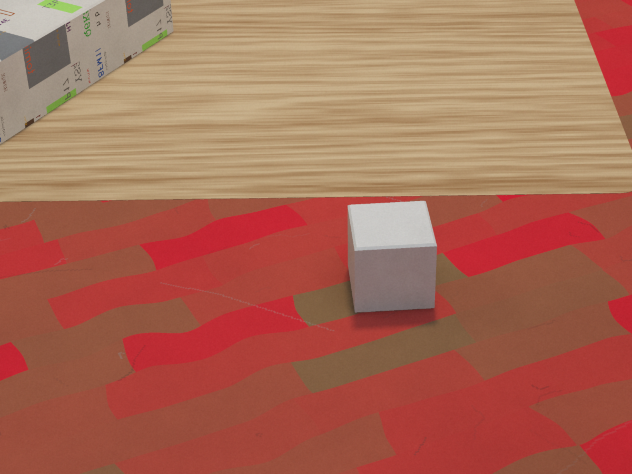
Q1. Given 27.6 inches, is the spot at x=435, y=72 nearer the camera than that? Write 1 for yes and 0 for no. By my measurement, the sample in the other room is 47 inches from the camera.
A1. 1

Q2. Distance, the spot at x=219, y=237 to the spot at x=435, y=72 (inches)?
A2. The 3D distance between the spot at x=219, y=237 and the spot at x=435, y=72 comes to 6.4 inches.

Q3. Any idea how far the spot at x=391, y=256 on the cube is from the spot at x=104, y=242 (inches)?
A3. The direct distance between the spot at x=391, y=256 on the cube and the spot at x=104, y=242 works out to 4.7 inches.

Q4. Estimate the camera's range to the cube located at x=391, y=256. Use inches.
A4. The z-distance from the camera to the cube located at x=391, y=256 is 17.1 inches.

